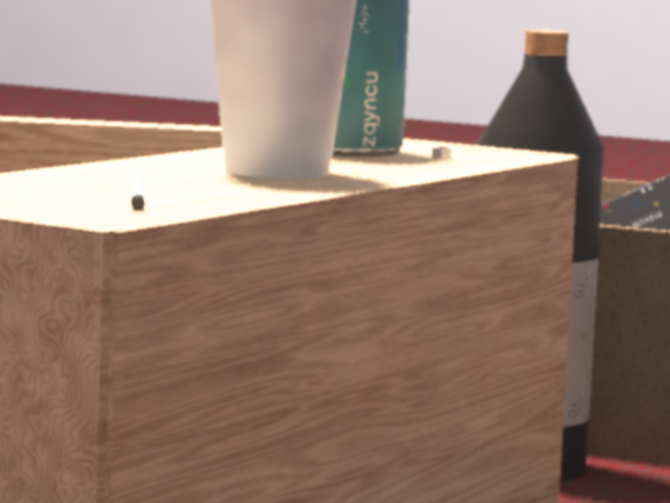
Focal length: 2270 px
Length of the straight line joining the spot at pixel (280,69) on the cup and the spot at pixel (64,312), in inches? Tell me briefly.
Approximately 10.5 inches.
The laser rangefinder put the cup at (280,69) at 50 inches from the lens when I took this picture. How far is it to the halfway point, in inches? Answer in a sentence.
That would be 25 inches.
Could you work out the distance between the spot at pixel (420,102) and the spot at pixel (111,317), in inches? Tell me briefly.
132.7 inches
